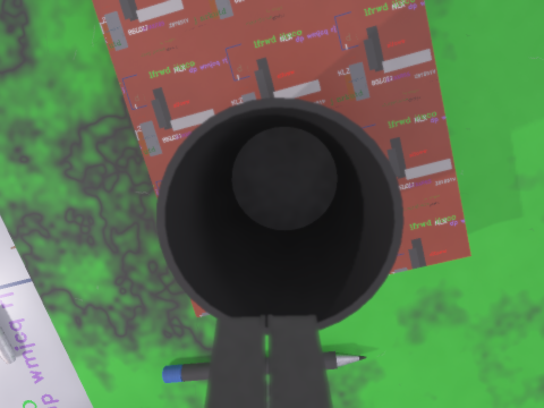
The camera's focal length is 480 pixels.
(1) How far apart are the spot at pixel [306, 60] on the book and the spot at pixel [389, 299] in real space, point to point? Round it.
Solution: roughly 0.14 metres
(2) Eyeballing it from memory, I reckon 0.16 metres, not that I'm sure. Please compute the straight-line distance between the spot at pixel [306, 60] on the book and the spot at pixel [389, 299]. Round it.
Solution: roughly 0.14 metres
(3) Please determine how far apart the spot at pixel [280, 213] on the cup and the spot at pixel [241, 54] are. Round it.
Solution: roughly 0.08 metres
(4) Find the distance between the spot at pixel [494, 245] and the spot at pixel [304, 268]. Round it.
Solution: roughly 0.13 metres
